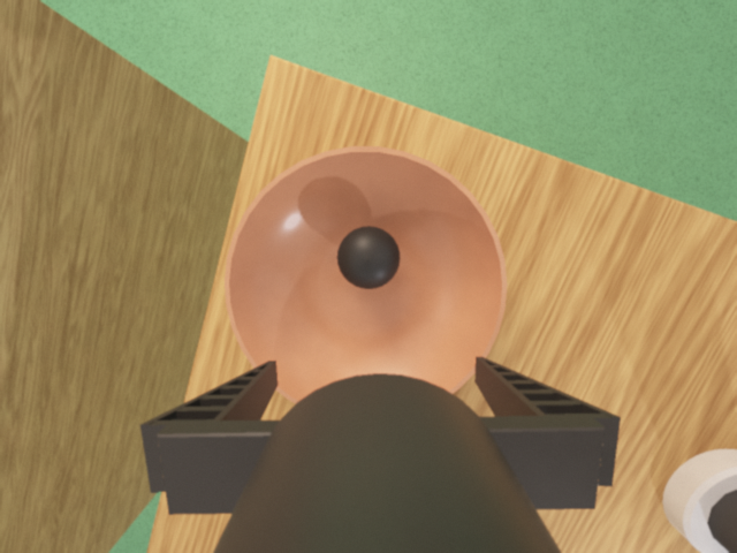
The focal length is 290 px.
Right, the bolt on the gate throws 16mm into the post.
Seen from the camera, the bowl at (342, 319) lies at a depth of 231mm.
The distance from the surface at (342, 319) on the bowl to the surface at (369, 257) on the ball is 72mm.
